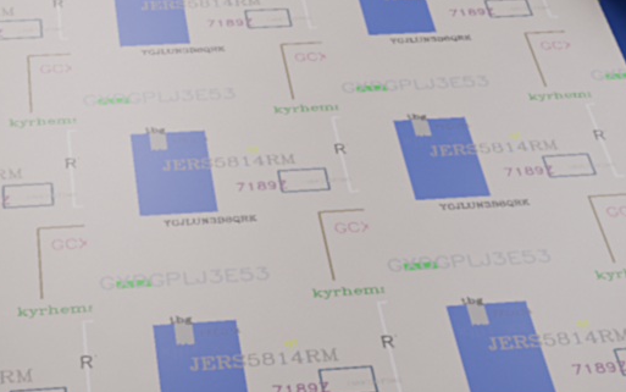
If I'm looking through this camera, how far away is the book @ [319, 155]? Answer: 42.6 centimetres
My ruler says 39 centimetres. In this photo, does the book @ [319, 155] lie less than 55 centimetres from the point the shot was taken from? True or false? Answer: true
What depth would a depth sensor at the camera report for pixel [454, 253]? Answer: 36.9 centimetres
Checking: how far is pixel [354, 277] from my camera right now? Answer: 36.2 centimetres
